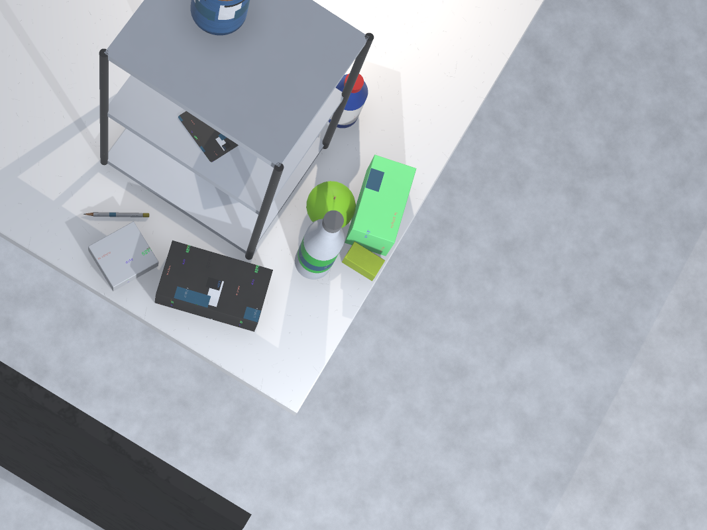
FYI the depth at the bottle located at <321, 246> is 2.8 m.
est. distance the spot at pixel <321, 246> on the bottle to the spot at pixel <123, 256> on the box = 0.4 m
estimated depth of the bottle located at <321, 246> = 2.8 m
